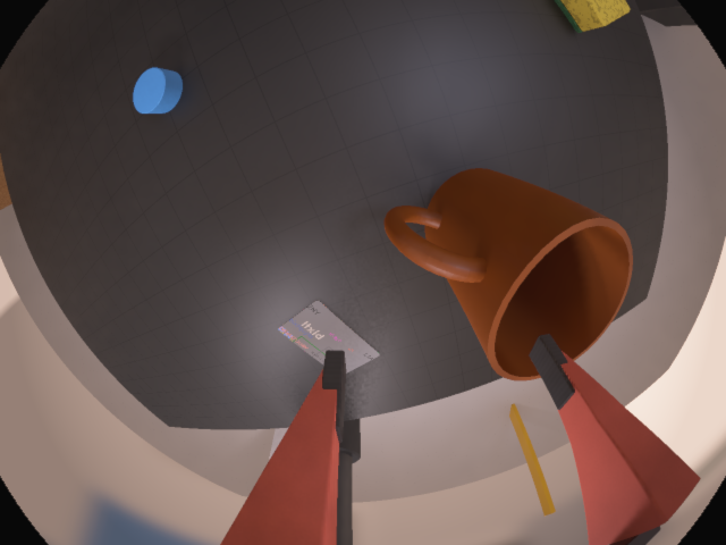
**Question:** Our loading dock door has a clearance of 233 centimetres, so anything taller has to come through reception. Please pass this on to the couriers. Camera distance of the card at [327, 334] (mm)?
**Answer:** 227 mm

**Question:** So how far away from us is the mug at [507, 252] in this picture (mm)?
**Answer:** 82 mm

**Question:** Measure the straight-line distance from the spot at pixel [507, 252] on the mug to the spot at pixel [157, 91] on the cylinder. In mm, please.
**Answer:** 222 mm

